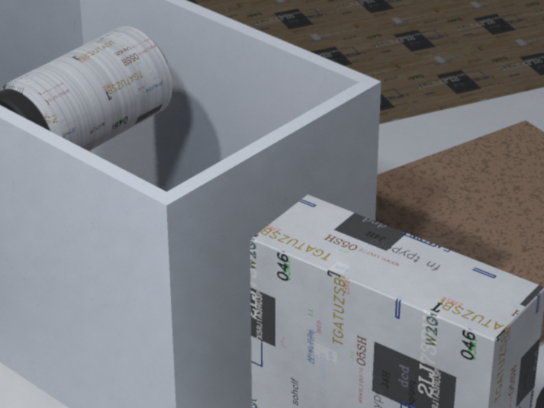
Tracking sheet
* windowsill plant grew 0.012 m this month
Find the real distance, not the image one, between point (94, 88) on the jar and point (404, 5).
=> 2.688 m
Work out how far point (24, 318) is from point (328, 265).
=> 0.288 m
